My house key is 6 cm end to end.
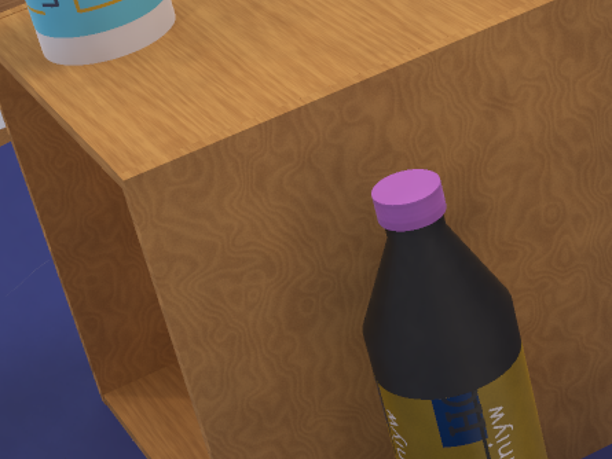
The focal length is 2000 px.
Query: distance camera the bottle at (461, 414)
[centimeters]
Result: 86.7 cm
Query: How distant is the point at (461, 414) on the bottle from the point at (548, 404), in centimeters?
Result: 14 cm
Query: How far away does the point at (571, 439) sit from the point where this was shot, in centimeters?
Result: 101 cm
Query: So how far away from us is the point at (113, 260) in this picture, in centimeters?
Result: 113.8 cm
